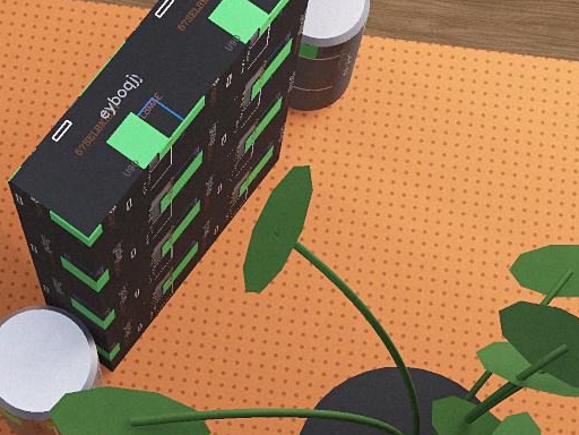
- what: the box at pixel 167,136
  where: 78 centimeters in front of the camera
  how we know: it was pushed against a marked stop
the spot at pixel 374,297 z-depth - 108.5 centimeters
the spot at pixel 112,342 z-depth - 98.5 centimeters
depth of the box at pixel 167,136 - 78 centimeters
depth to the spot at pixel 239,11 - 80.5 centimeters
